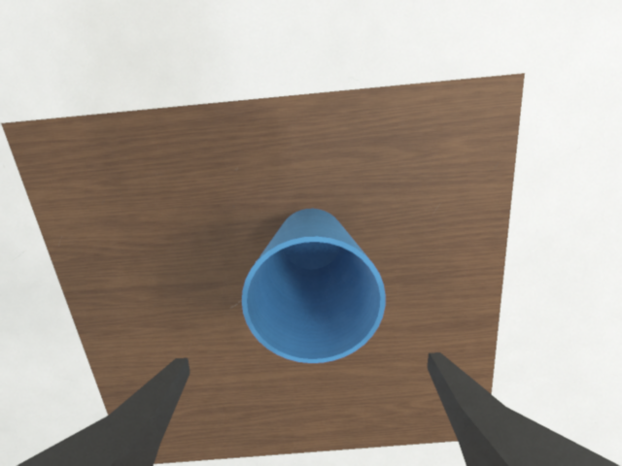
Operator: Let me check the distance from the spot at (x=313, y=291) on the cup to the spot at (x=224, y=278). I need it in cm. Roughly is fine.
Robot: Around 9 centimeters.
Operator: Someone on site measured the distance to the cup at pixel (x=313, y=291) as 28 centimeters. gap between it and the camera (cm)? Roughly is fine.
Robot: That's given as 28 centimeters.
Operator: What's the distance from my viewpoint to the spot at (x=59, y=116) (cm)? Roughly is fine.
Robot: It's 27 centimeters away.
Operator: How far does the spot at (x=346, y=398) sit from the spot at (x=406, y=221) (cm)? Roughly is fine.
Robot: Straight line: 21 centimeters.
